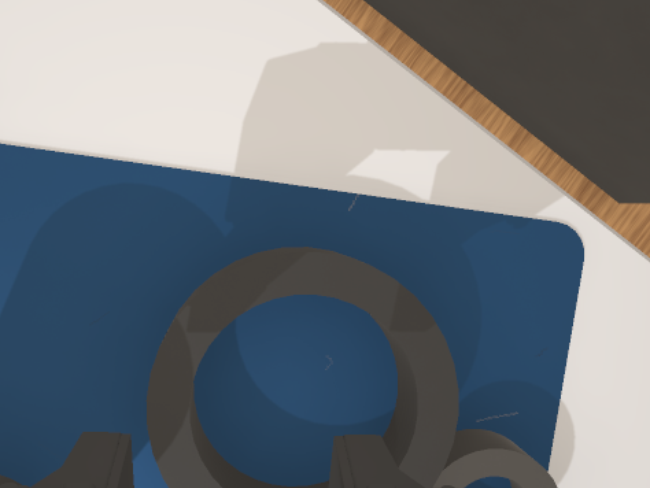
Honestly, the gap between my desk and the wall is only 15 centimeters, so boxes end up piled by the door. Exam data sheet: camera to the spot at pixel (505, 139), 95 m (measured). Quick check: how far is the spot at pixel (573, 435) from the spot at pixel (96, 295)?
That's roughly 18.8 centimeters.
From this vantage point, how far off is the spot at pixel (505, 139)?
I think there's been a mix-up: it looks like 95.1 centimeters, not 95 m.
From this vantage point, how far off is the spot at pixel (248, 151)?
It's 21.8 centimeters away.
